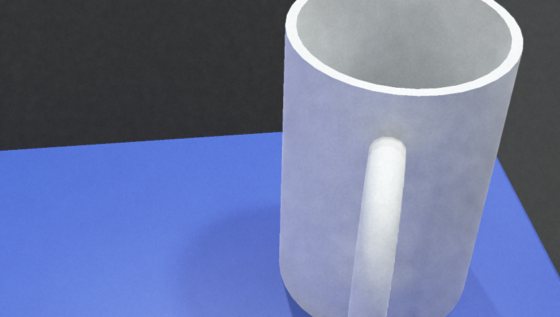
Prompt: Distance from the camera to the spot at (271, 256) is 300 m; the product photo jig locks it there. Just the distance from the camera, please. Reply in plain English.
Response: That 300 m doesn't fit this picture. I'd estimate 295 mm.

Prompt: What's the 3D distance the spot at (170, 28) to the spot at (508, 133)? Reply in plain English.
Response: Roughly 1125 mm.

